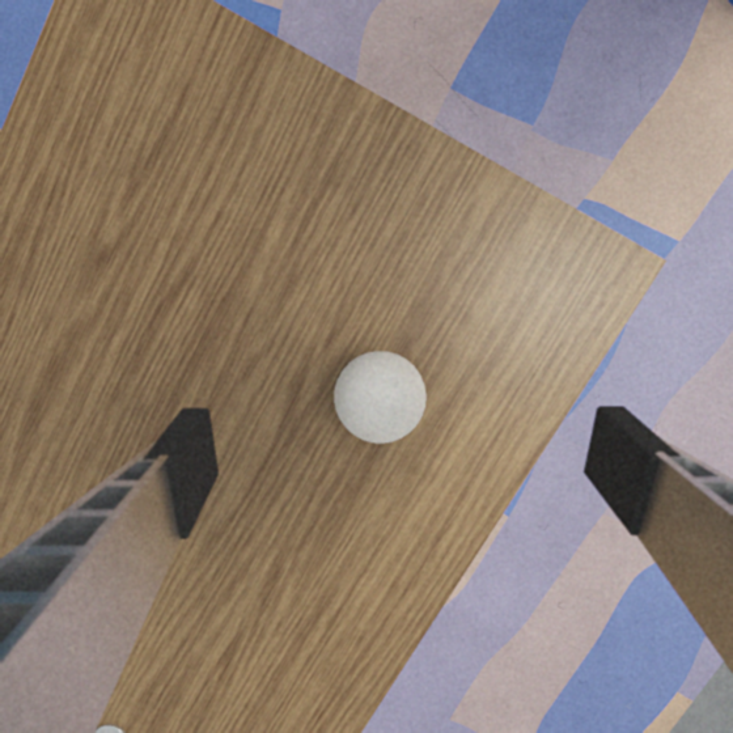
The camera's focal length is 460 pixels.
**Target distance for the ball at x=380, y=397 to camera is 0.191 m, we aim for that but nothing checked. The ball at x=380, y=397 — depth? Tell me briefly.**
Maybe 0.196 m.

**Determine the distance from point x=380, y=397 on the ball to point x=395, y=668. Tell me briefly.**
I get 0.168 m.

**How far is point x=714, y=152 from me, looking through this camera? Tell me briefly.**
Depth: 0.216 m.

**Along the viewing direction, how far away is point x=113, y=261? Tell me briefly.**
Maybe 0.238 m.

